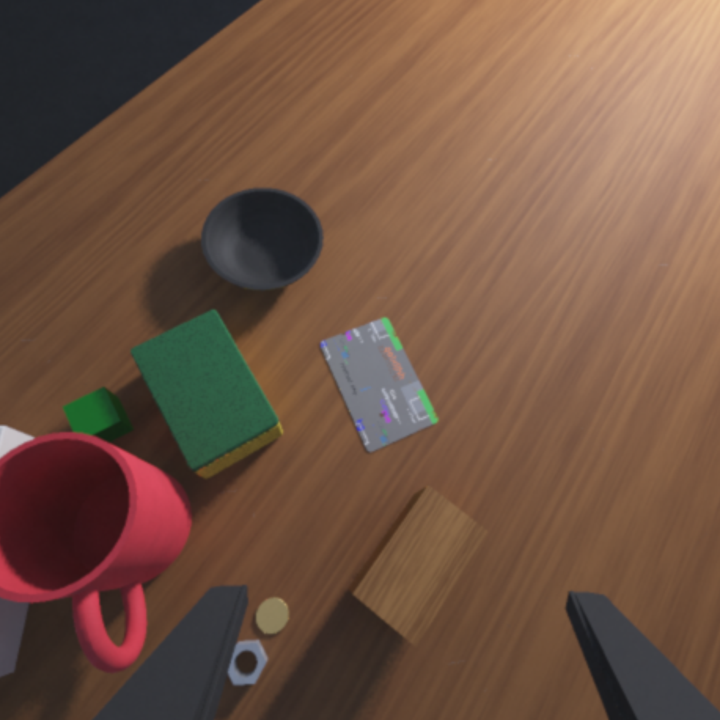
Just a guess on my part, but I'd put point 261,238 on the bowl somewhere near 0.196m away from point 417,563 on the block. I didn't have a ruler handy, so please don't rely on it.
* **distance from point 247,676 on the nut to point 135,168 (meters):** 0.362
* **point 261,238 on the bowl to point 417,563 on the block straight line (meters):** 0.254
